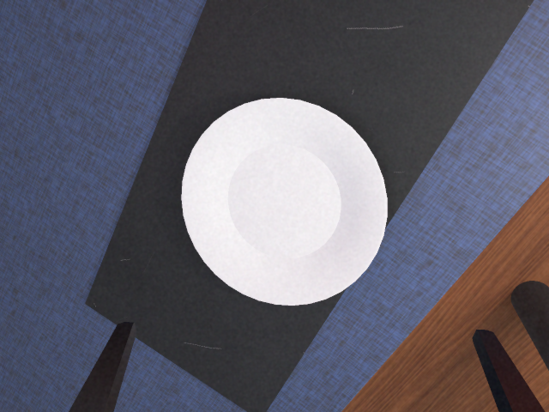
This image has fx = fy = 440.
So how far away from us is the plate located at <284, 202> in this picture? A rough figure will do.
About 0.45 meters from the camera.
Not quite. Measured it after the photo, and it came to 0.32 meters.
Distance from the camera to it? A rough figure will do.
0.32 meters, as you mentioned.
